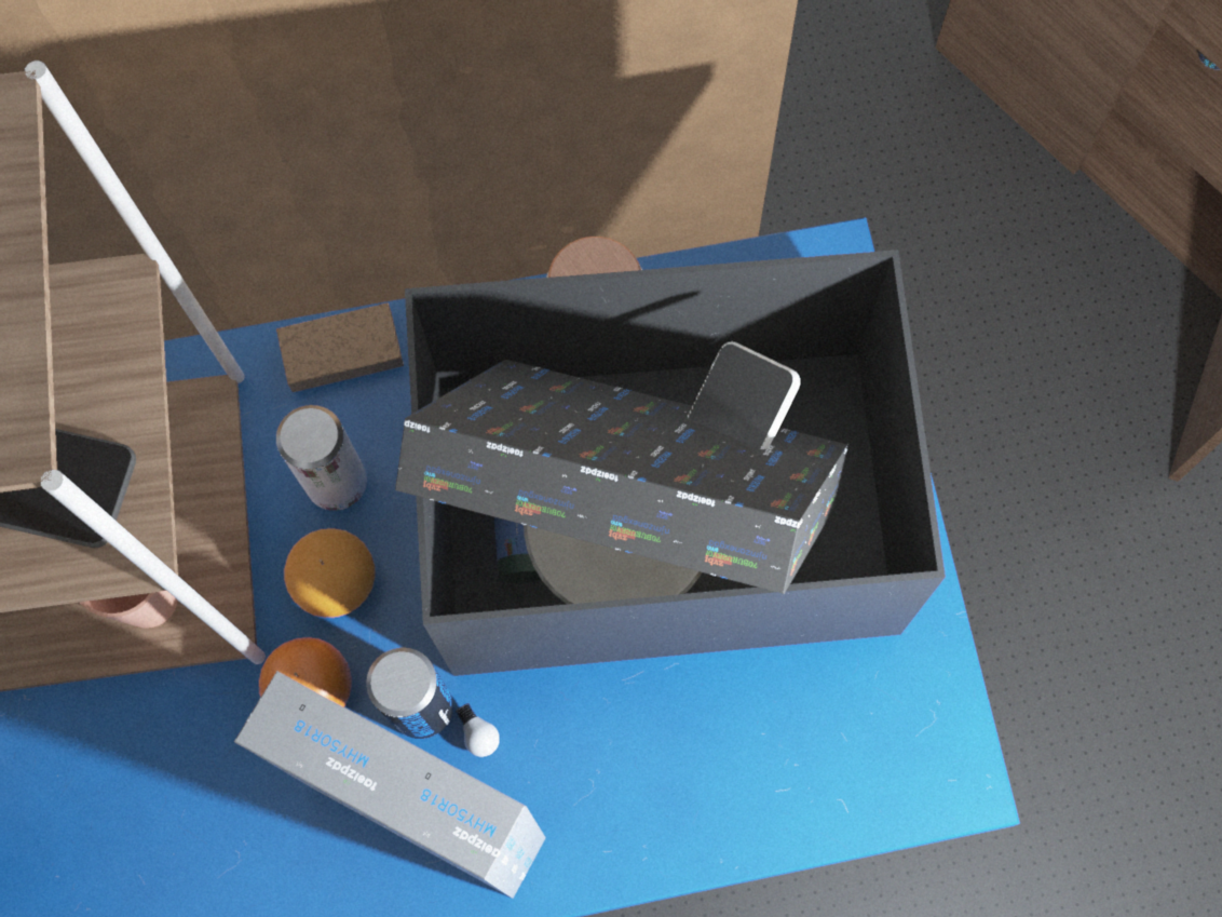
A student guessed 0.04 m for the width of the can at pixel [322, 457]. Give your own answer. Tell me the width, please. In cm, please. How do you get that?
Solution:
Depth ≈ 136.1 cm
Edges: (295, 476), (349, 440)
Span in the image = √((349 - 295)² + (476 - 440)²) = 65 px
Focal length ≈ 1710 px
Physical span = depth × span in the image / focal length = 136.1 × 65 / 1710 = 5.2 cm
